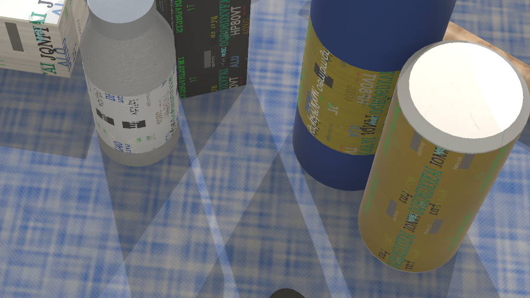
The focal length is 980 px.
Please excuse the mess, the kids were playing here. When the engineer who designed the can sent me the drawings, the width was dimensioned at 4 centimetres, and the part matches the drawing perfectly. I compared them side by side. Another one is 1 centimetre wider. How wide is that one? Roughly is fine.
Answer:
That would be 5 centimetres.
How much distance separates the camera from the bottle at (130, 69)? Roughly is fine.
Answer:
35 centimetres.
